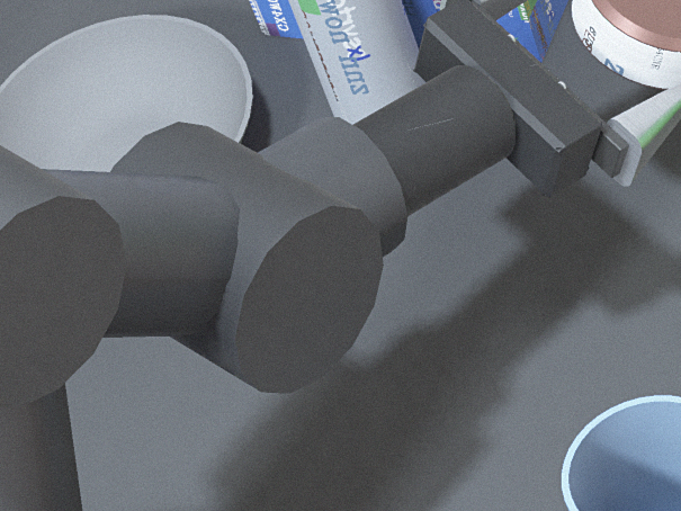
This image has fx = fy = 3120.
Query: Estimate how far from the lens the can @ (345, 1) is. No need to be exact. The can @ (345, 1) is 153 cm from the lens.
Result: 153 cm
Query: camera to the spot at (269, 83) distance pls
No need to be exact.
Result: 166 cm
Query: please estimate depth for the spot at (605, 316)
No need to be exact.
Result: 149 cm
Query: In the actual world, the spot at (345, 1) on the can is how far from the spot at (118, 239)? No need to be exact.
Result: 39 cm
